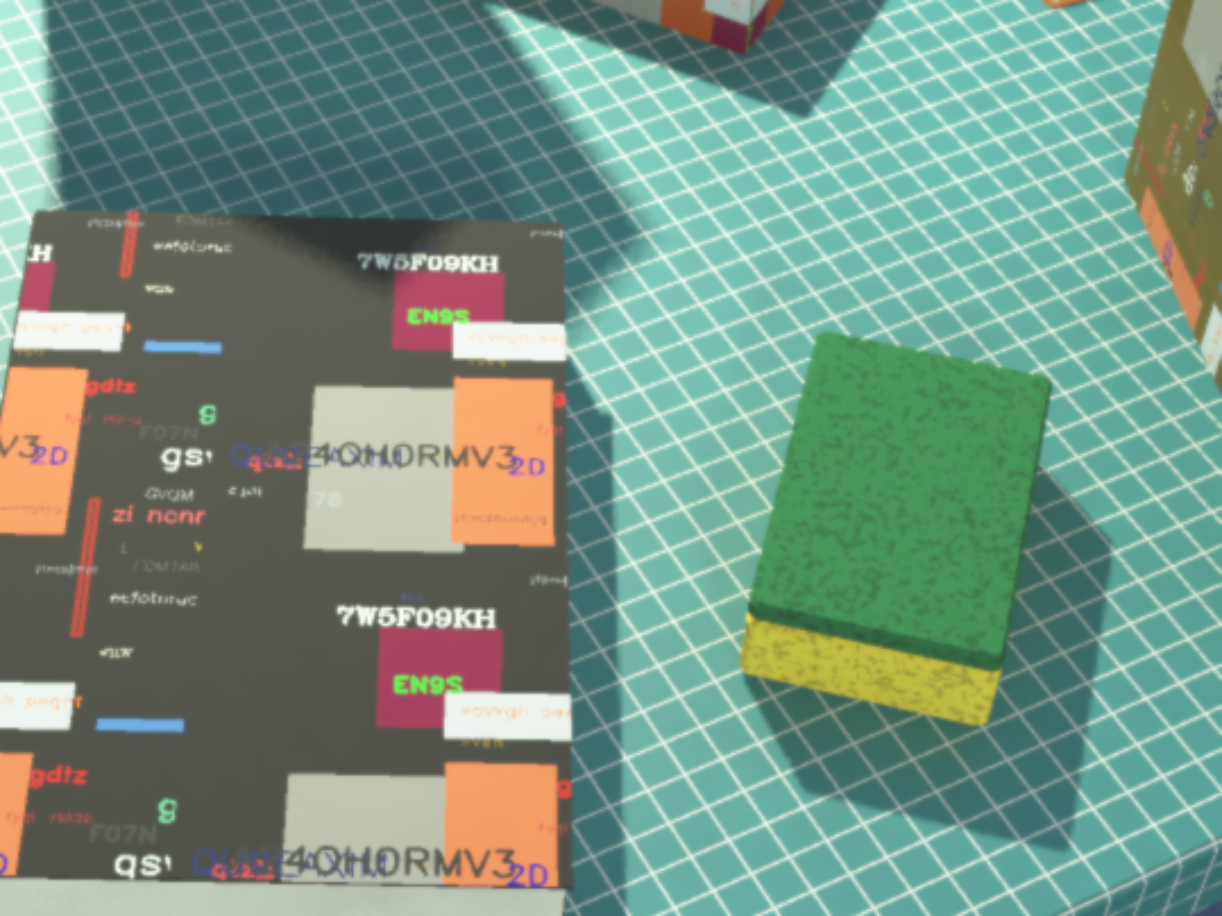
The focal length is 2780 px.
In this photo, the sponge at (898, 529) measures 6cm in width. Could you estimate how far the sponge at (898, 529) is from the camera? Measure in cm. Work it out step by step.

True size: about 6.0 cm (given)
Edges: (776, 498), (1022, 553)
Size in pixels = sqrt((1022 - 776)^2 + (553 - 498)^2) = 252 px
Distance from the camera = focal length * true size / size in pixels = 2780 * 6.0 / 252 = 66.2 cm
